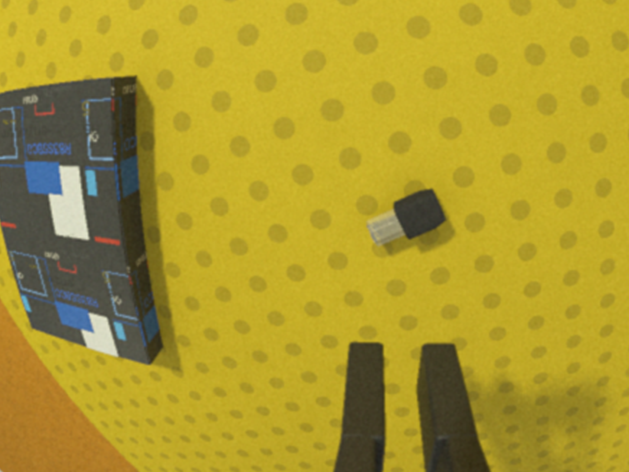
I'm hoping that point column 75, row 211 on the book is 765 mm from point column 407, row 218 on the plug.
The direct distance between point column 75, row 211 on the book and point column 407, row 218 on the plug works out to 181 mm.
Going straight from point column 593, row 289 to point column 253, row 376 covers 222 mm.
